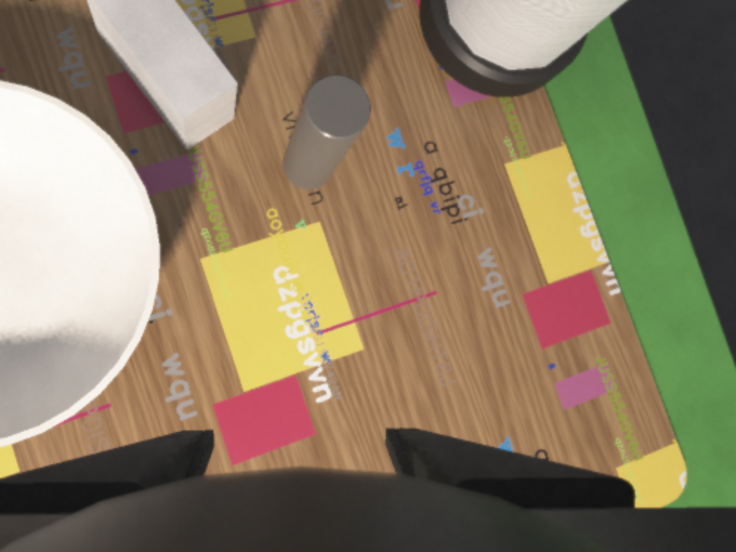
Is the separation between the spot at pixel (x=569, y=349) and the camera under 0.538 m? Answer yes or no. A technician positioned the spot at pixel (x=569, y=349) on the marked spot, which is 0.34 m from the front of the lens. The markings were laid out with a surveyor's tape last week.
yes

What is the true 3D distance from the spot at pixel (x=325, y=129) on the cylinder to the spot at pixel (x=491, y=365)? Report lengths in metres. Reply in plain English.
Straight-line distance, the spot at pixel (x=325, y=129) on the cylinder to the spot at pixel (x=491, y=365): 0.158 m.

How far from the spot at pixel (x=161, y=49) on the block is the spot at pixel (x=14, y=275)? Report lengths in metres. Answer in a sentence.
The 3D distance between the spot at pixel (x=161, y=49) on the block and the spot at pixel (x=14, y=275) comes to 0.123 m.

